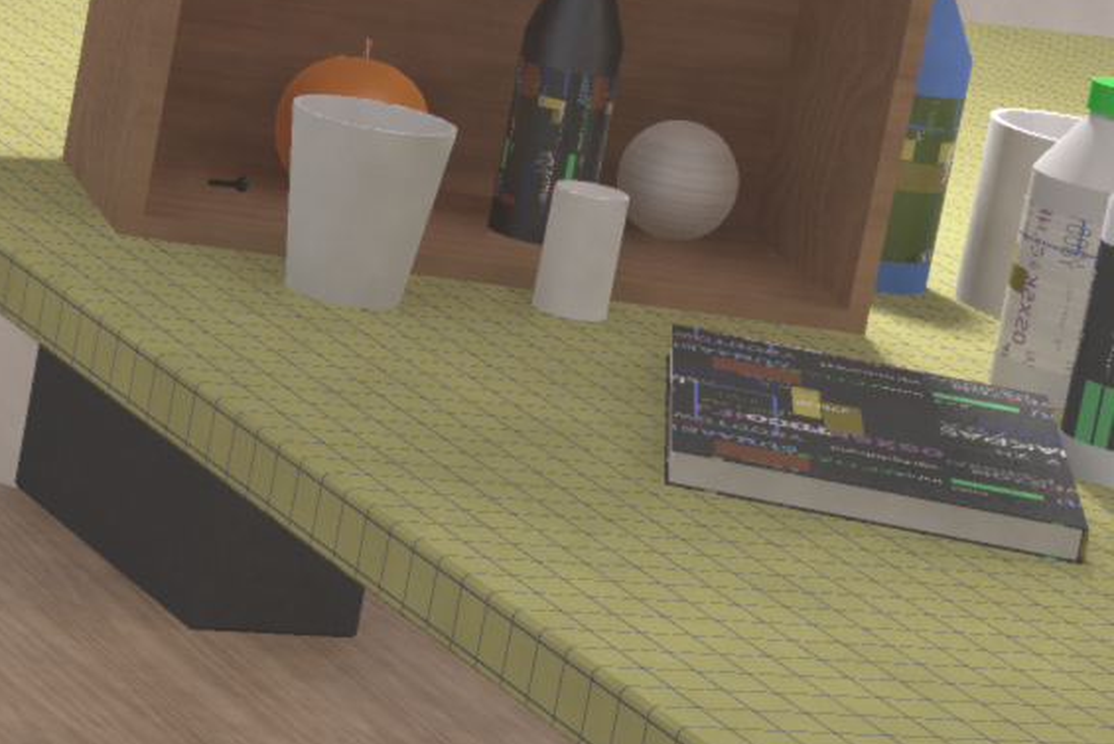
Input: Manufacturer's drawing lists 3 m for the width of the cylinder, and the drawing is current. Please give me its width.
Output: I think there's been a mix-up: it looks like 3 centimeters, not 3 m.
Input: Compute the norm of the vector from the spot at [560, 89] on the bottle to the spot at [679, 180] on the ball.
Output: 9 centimeters
